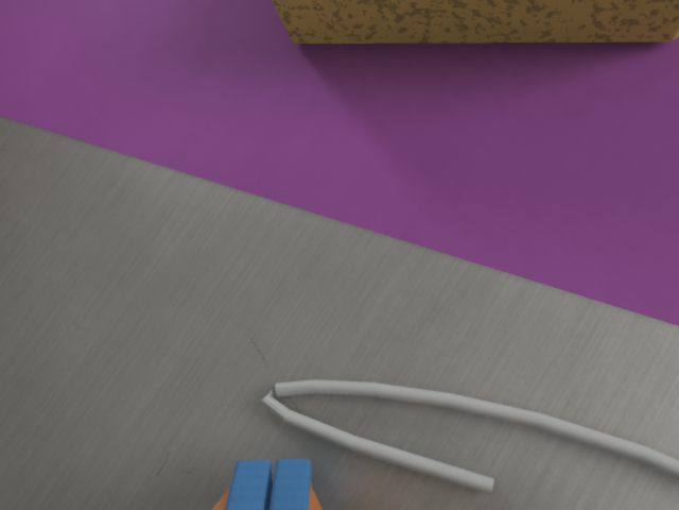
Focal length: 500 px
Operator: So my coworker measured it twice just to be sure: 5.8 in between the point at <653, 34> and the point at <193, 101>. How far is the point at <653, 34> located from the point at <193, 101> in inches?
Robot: 5.8 in.
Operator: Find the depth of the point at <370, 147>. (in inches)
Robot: Roughly 6.2 in.
